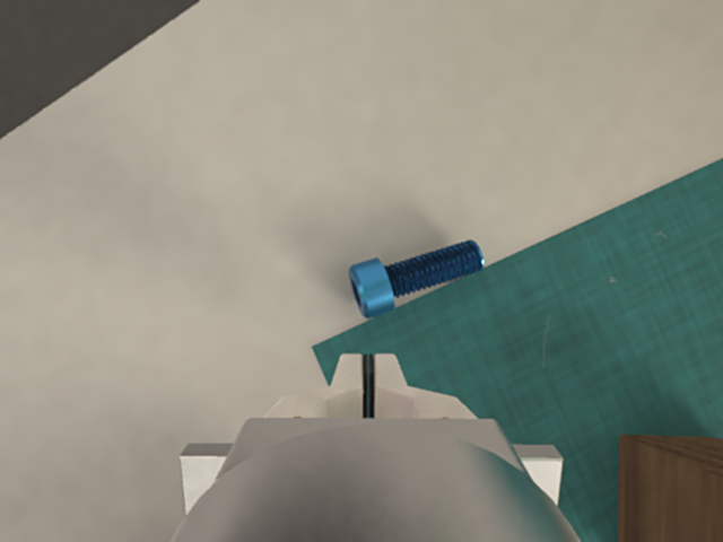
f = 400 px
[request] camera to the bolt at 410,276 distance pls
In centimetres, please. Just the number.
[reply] 17.2
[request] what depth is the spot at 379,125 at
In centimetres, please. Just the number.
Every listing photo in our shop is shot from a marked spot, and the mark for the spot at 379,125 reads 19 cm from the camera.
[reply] 19
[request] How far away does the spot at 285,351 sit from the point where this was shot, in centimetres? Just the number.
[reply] 17.6
